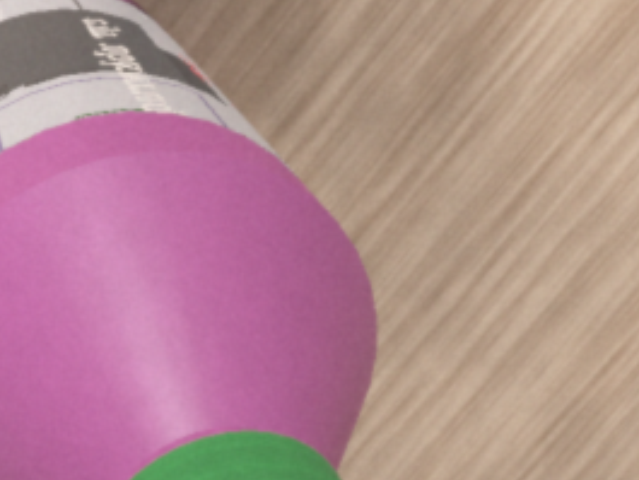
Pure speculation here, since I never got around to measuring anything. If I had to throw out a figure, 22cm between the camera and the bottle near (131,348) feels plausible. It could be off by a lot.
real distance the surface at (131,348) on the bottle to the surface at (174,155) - 3cm
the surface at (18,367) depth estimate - 13cm
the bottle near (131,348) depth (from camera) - 13cm
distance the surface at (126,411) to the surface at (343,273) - 4cm
